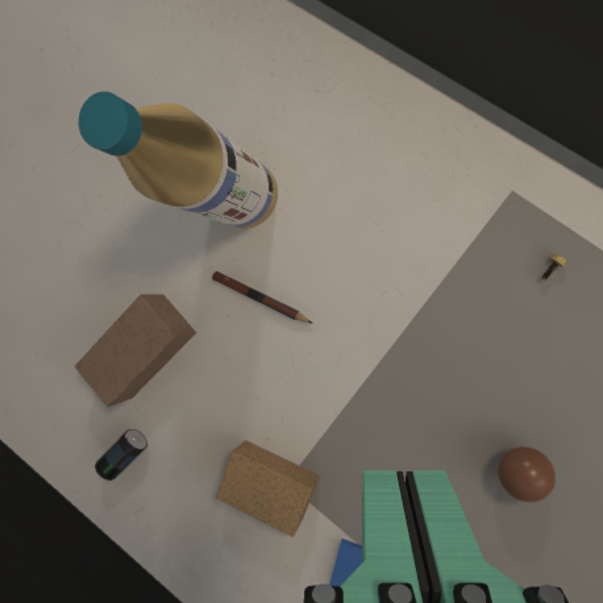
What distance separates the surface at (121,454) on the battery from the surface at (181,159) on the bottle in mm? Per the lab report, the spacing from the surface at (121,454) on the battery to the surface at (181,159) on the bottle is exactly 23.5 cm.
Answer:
235
